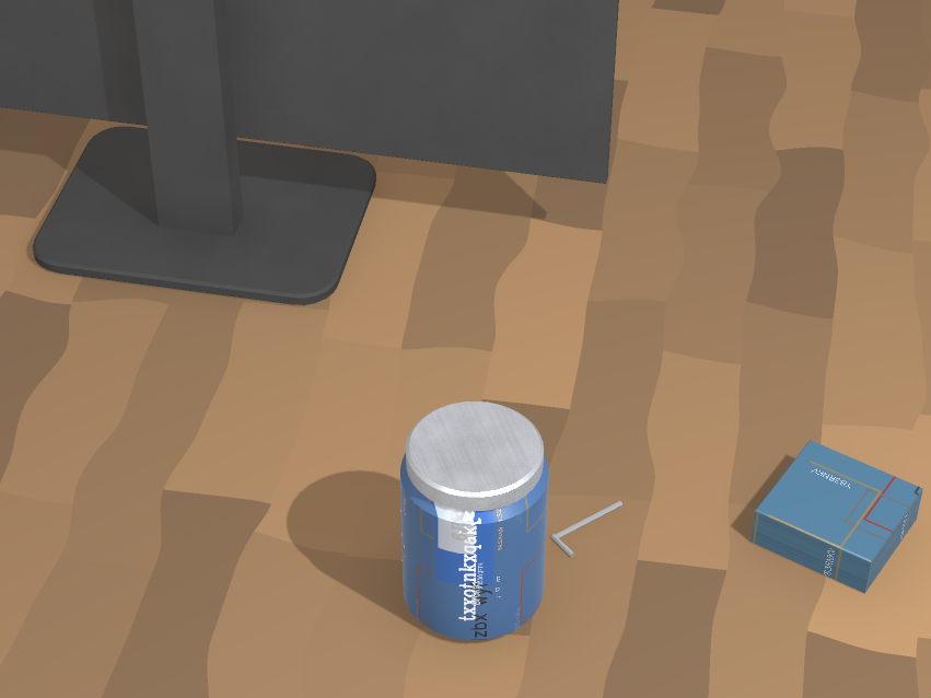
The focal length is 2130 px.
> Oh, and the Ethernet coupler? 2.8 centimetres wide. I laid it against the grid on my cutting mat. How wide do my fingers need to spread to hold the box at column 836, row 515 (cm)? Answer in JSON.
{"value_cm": 8.5}
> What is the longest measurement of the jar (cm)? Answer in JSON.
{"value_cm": 14.1}
